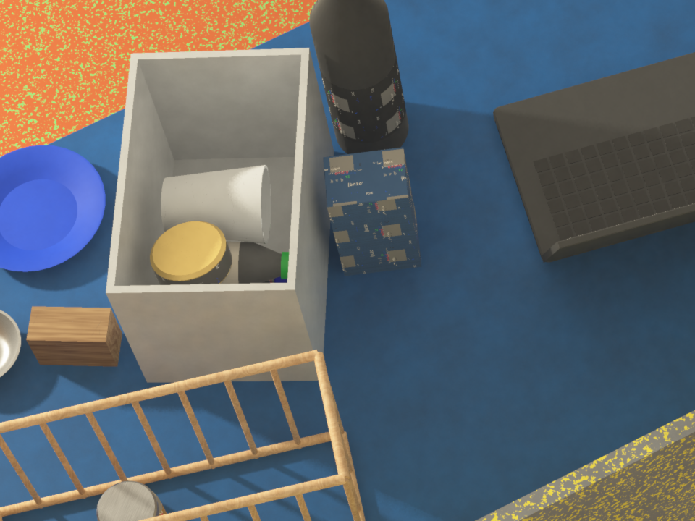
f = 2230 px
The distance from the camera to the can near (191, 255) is 2.39 metres.
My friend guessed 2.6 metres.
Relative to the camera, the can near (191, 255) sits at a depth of 2.39 metres.
